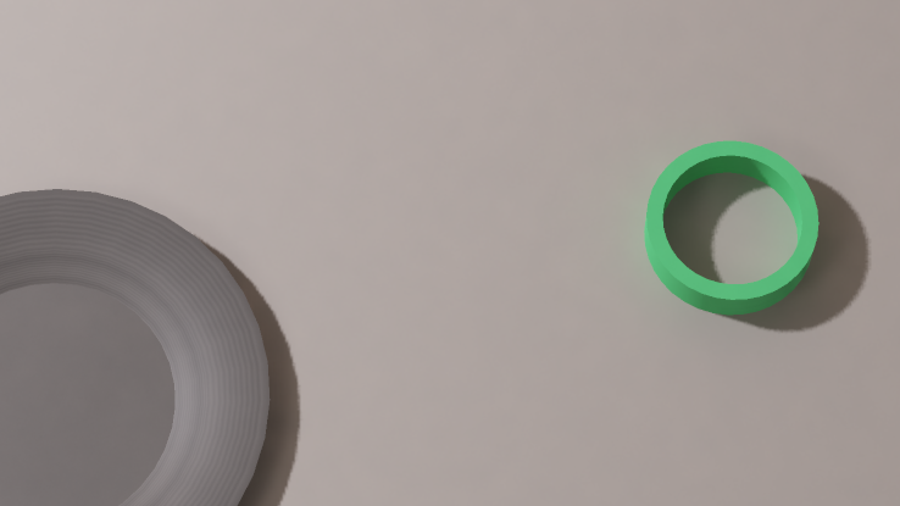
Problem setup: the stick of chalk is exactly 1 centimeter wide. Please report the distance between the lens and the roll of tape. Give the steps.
True size ≈ 9.2 cm
Endpoints: (648, 204), (812, 251)
Size in pixels = √((812 - 648)² + (251 - 204)²) = 171 px
Focal length ≈ 2650 px
Distance from the camera = focal length · true size / size in pixels = 2650 · 9.2 / 171 = 142.6 cm
